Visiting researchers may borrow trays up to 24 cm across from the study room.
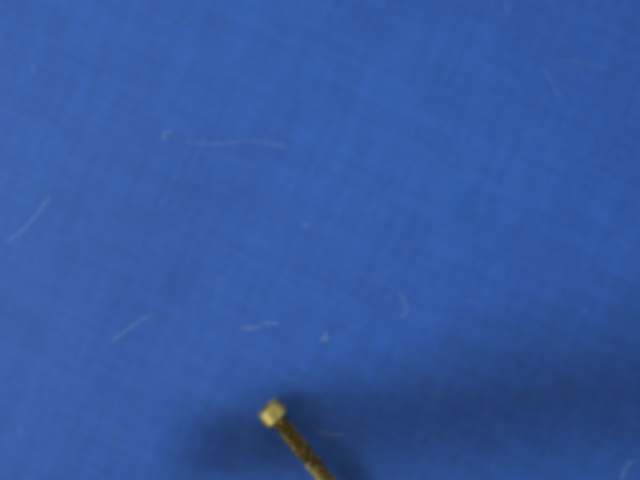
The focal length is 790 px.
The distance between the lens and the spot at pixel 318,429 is 15 cm.
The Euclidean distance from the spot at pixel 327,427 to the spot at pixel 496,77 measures 7 cm.
